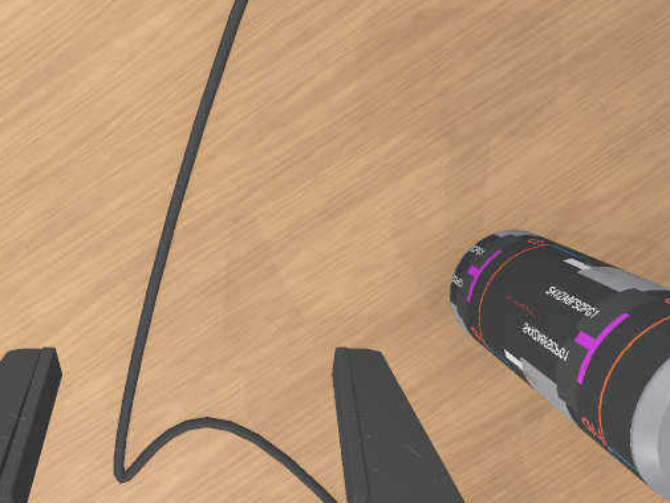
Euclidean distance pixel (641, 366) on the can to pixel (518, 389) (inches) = 5.7
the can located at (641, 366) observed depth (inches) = 7.4
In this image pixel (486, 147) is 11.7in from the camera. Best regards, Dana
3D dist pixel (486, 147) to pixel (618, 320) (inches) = 4.4
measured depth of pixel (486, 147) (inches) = 11.7
